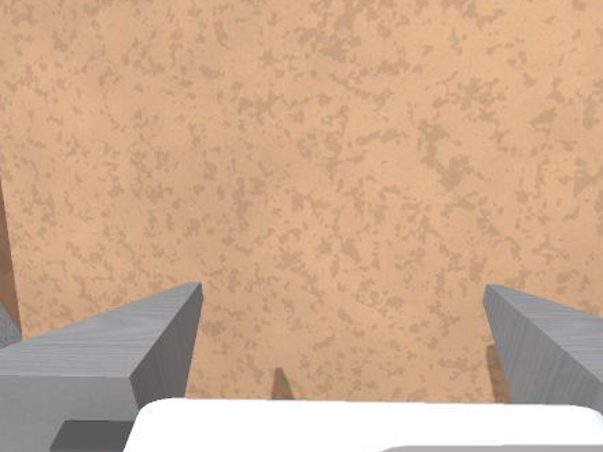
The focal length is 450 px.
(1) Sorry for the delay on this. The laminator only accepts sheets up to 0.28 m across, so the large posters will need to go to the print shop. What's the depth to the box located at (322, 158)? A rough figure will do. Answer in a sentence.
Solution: The depth is 0.14 m.
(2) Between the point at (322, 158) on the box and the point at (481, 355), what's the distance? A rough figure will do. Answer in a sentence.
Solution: That's roughly 0.08 m.
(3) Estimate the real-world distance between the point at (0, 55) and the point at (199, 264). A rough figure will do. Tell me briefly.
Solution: Around 0.1 m, point to point.
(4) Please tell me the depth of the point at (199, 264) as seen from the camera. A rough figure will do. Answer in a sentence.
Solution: It's about 0.16 m away.
